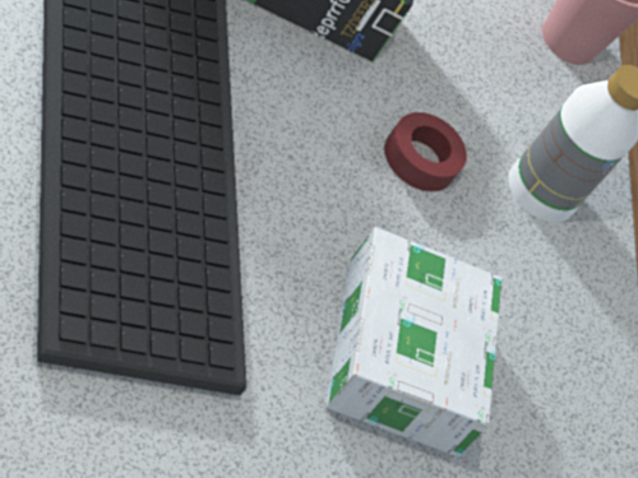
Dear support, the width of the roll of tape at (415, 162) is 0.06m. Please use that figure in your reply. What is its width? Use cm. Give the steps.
Real size = 6.0 cm (as stated)
Answer: 6.0 cm
